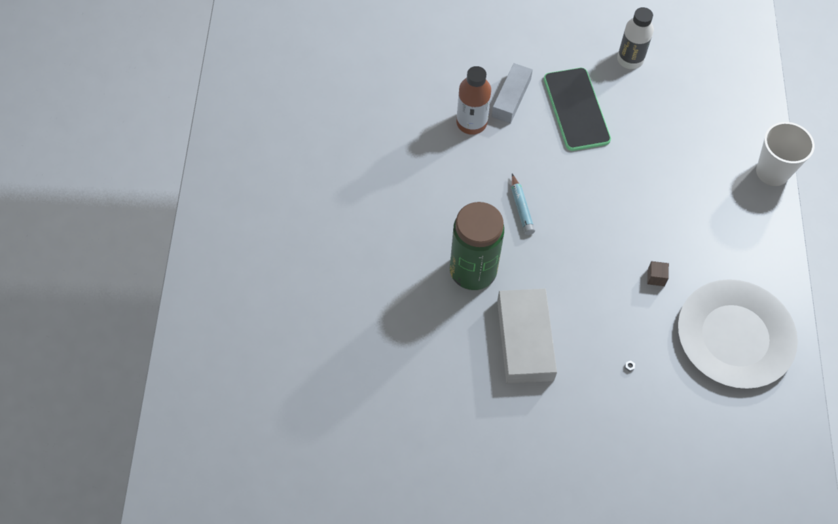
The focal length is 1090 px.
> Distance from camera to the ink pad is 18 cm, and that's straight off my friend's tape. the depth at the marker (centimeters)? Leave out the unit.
168
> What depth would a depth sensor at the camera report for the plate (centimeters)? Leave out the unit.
160
